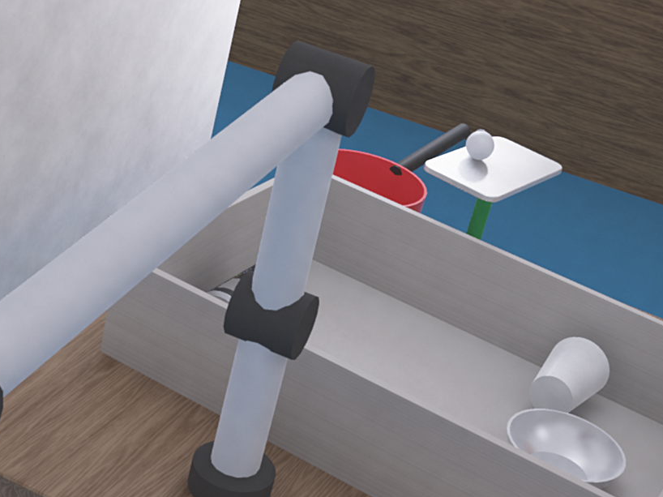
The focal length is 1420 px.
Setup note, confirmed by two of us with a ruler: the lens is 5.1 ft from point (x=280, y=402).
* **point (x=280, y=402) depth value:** 5.1 ft
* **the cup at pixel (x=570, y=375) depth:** 5.7 ft
